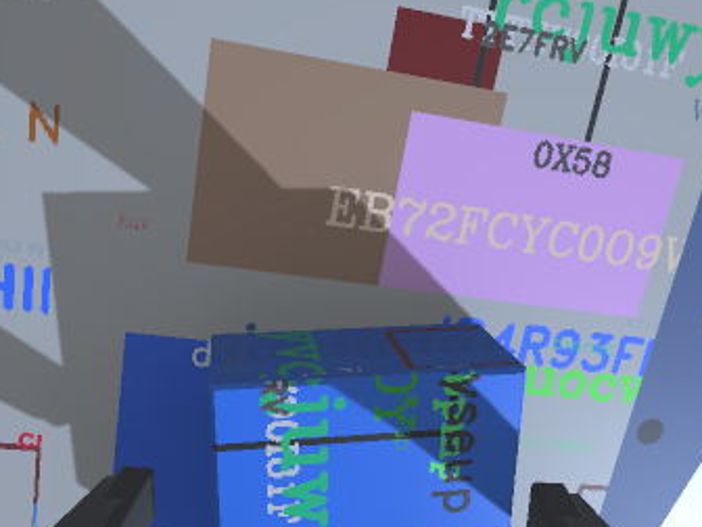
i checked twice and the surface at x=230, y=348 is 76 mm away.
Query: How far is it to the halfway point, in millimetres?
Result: 38
